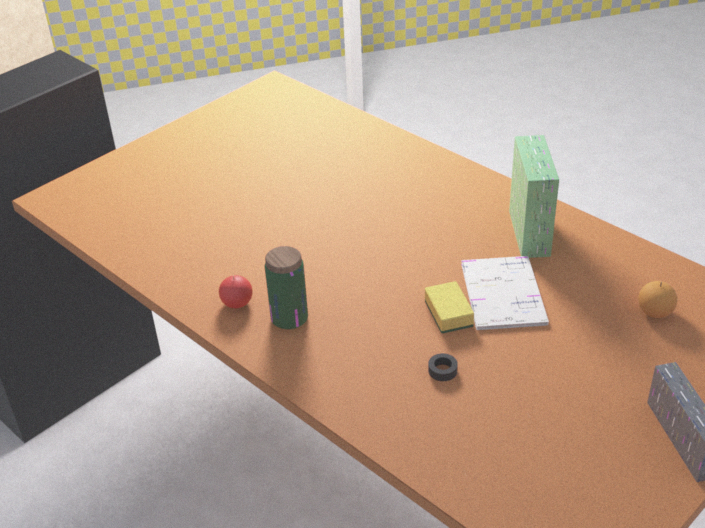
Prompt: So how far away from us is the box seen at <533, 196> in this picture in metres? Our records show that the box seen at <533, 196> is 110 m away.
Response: About 1.93 m, going by the photo. Is 110 m a typo?

